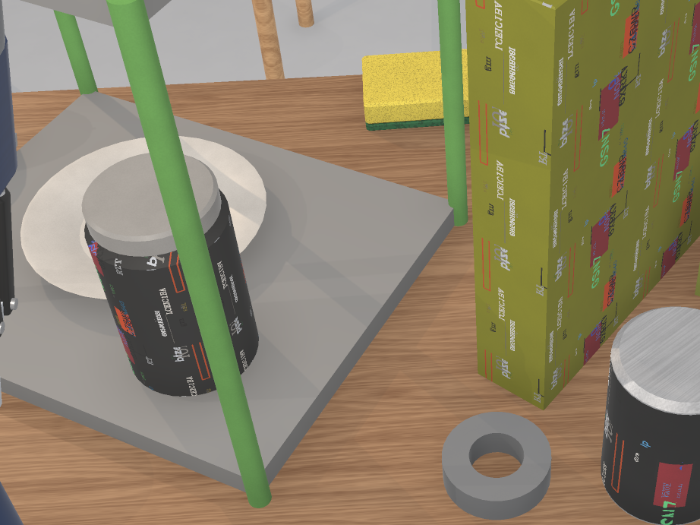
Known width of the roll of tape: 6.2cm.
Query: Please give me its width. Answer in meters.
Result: 0.062 meters
